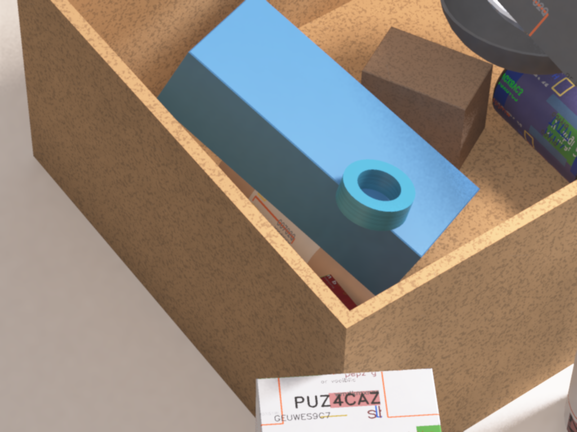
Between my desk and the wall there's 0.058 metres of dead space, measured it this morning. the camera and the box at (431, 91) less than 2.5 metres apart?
yes
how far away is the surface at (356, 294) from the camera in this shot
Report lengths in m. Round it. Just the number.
1.7
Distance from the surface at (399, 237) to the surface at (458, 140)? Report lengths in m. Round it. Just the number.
0.2
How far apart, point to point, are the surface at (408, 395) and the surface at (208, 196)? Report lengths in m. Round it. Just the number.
0.2
